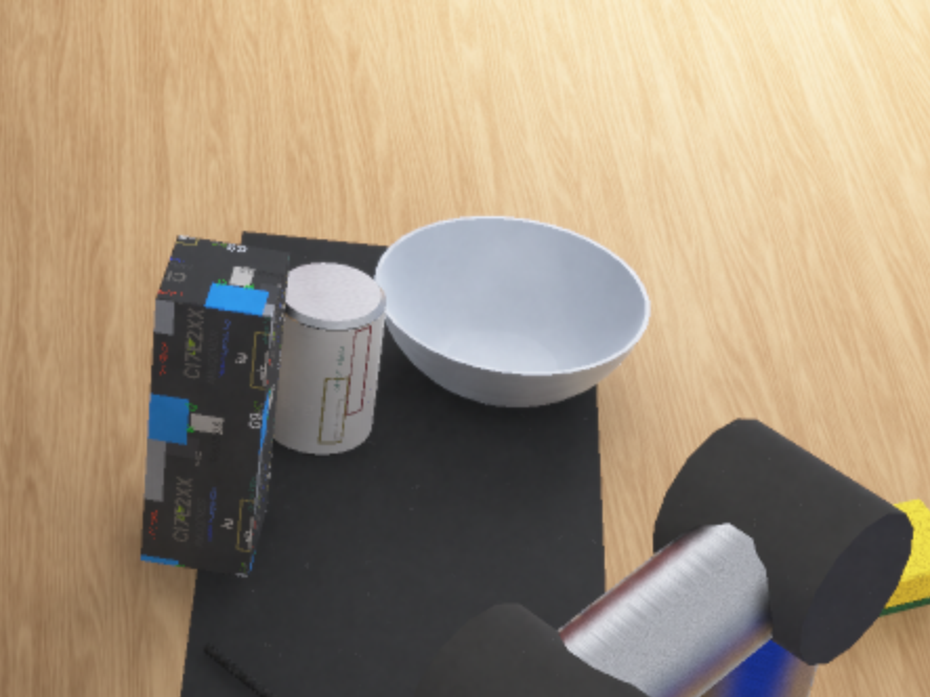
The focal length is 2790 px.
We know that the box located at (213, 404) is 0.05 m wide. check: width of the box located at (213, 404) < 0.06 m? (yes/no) Yes.
